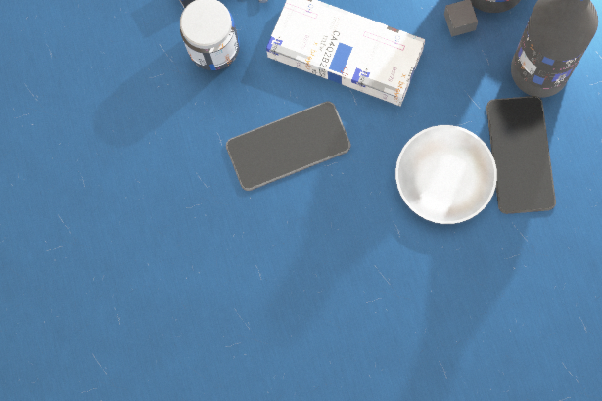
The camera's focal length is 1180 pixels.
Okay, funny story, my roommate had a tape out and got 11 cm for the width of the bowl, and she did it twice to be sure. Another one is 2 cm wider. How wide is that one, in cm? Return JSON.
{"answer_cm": 13}
